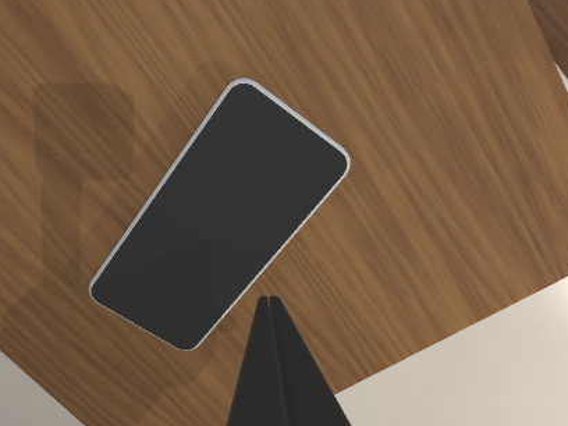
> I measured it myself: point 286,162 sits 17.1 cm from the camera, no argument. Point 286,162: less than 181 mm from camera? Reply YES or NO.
YES
